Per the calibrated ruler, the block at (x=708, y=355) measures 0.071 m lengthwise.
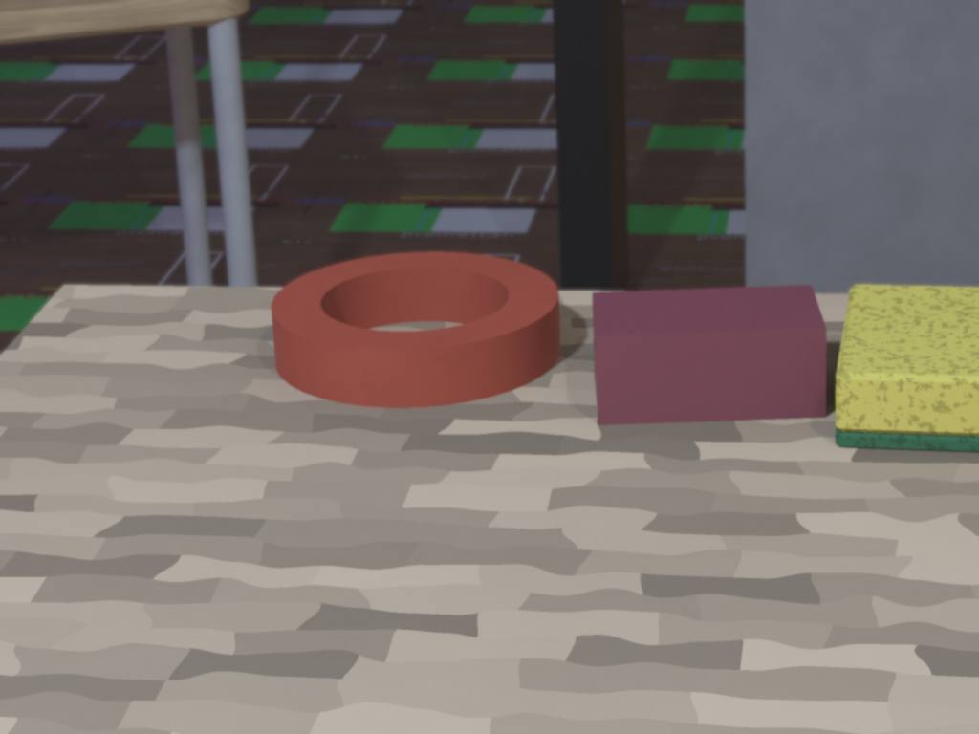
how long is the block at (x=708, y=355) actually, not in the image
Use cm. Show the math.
Real span ~ 7.1 cm (given)
No estimate is needed, so the answer is 7.1 cm.
